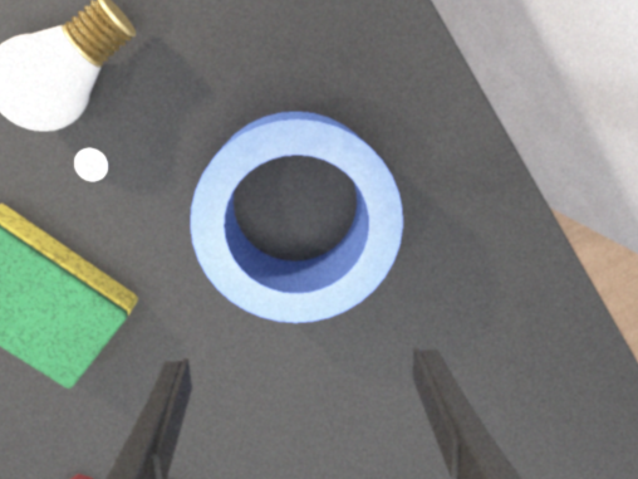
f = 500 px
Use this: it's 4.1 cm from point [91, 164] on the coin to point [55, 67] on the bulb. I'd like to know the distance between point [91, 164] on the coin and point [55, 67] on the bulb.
4.1 cm
